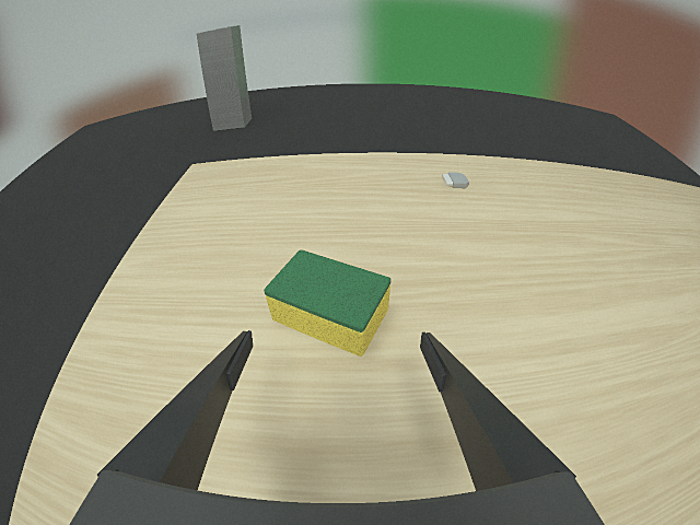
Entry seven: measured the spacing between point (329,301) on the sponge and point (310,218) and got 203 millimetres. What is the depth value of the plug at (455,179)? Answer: In camera coordinates, the plug at (455,179) has a depth of 522 millimetres.
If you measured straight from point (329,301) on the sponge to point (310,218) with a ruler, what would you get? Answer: The Euclidean distance from point (329,301) on the sponge to point (310,218) measures 203 millimetres.
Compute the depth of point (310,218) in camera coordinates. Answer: The distance between the lens and point (310,218) is 465 millimetres.
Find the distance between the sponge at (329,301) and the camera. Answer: Relative to the camera, the sponge at (329,301) sits at a depth of 289 millimetres.
